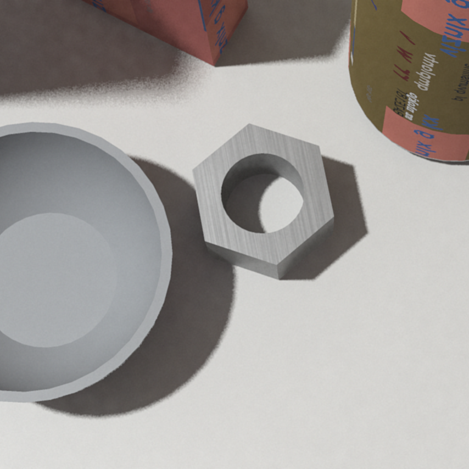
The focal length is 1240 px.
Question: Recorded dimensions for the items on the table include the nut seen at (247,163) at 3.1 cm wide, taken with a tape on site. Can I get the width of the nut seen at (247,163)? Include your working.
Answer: Physical size: about 3.1 cm, as given
There's nothing to calculate: the width is 3.1 cm.
